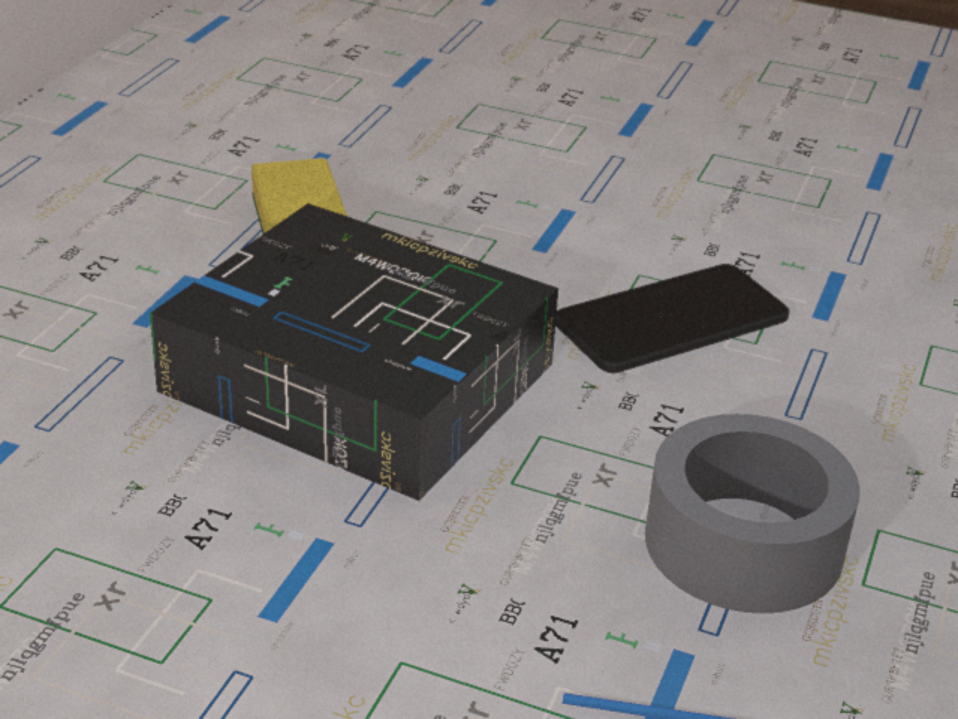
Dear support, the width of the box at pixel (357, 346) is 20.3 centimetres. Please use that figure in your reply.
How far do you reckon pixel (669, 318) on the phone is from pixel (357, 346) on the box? 23.6 centimetres
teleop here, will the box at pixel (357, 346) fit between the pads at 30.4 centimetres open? yep
